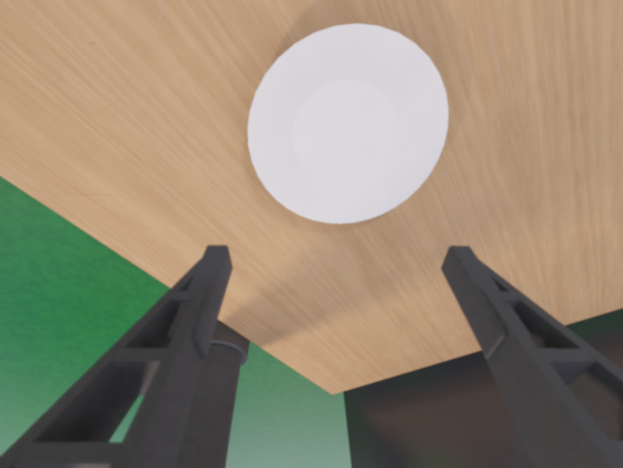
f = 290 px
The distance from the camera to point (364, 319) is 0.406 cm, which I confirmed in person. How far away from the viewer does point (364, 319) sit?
I think there's been a mix-up: it looks like 0.406 metres, not 0.406 cm.

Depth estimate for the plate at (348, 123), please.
about 0.229 metres

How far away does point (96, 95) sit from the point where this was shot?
about 0.214 metres

